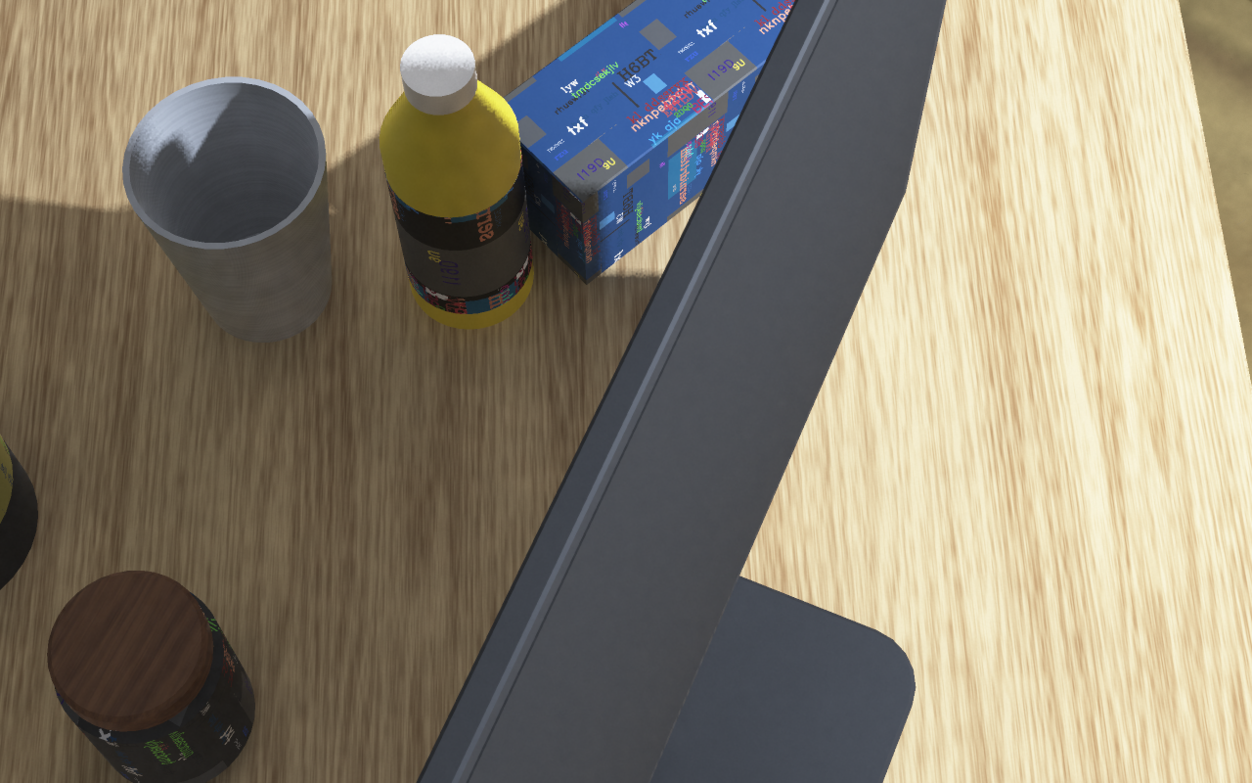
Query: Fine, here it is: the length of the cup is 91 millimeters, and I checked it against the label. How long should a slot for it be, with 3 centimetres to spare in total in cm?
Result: 12.1
